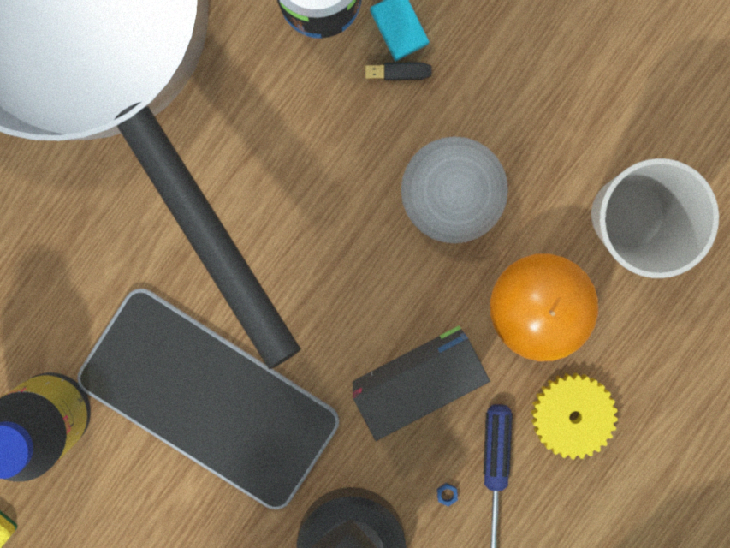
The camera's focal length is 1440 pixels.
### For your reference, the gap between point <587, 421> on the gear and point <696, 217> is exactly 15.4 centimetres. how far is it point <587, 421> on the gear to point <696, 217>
15.4 centimetres

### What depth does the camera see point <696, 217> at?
About 87.4 centimetres

